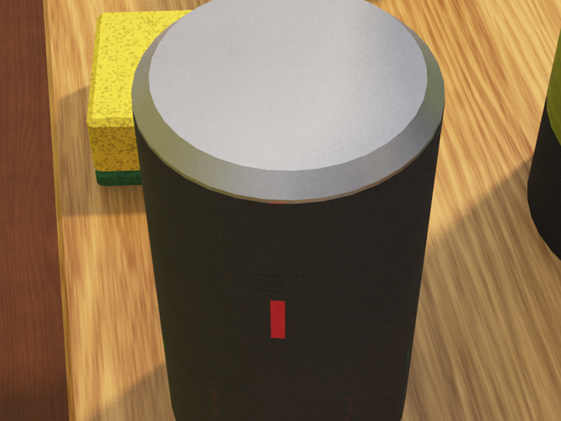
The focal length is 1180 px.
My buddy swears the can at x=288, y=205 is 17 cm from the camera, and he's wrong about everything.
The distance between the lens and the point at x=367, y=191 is 23.2 cm.
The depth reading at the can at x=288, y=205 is 22.9 cm.
